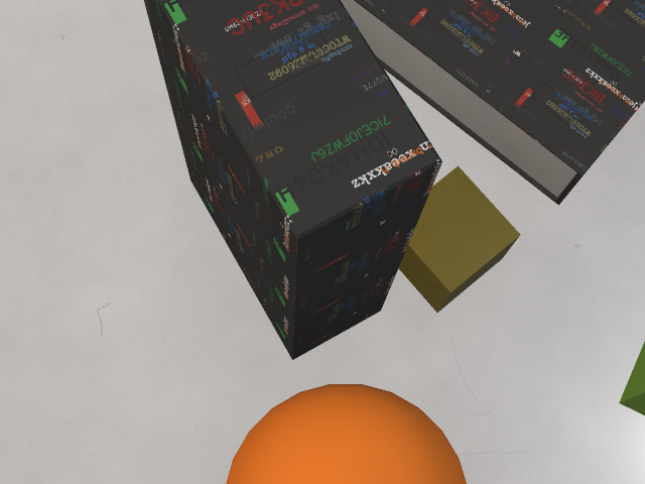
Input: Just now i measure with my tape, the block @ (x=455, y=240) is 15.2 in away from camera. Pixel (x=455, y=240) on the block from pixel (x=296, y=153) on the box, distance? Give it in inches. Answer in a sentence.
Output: I get 5.8 in.
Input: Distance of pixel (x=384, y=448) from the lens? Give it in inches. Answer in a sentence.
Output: It's 12.9 in away.
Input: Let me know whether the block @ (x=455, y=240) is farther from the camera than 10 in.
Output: yes
